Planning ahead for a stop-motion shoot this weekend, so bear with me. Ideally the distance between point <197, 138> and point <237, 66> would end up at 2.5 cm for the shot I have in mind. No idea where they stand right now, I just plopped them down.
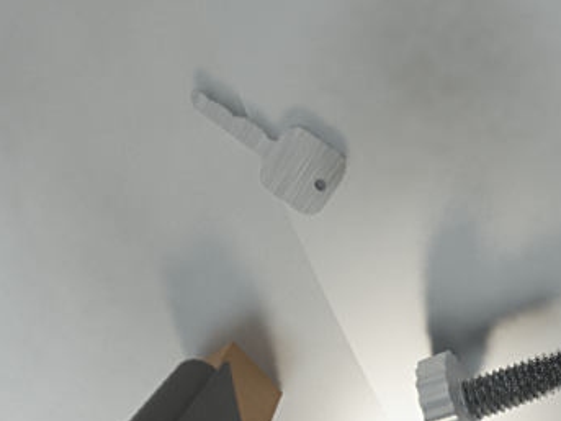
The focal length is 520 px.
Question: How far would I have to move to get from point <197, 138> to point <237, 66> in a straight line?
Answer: 2.9 cm.

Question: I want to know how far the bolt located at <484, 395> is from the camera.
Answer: 15 cm.

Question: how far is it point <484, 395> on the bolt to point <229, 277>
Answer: 9.9 cm.

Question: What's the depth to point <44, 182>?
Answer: 20.6 cm.

